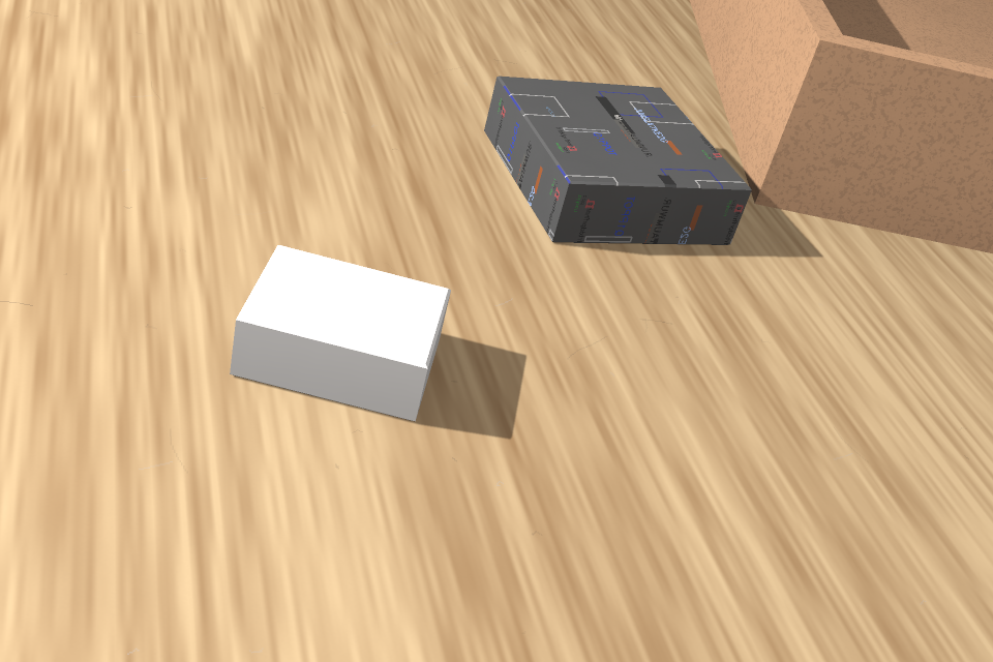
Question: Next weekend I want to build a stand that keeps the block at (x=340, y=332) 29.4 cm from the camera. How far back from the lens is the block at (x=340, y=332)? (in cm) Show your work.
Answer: Real size ≈ 5.5 cm
Endpoints: (243, 307), (434, 355)
Size in the image = √((434 - 243)² + (355 - 307)²) = 197 px
Focal length ≈ 1180 px
Depth = focal length × real size / size in the image = 1180 × 5.5 / 197 = 32.9 cm
